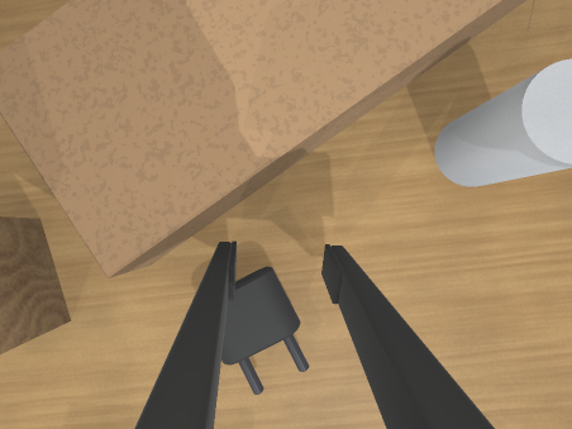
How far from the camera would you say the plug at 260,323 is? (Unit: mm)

That's 112mm.

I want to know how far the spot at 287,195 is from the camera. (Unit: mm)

132mm, roughly.

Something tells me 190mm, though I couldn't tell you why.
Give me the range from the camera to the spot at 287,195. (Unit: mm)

Looks like 132mm.

